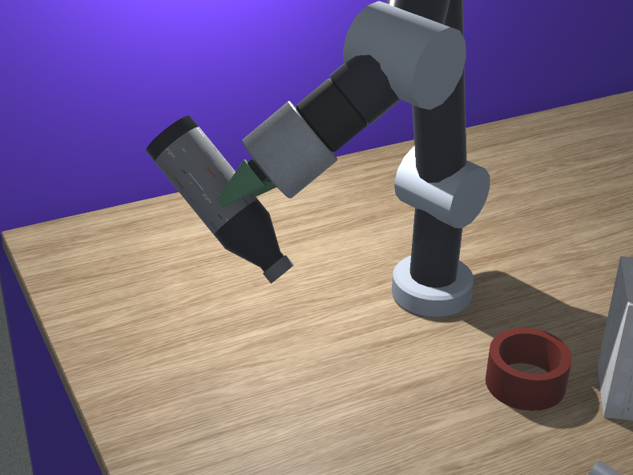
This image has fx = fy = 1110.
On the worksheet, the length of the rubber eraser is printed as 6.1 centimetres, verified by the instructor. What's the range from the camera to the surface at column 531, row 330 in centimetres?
138.1 centimetres
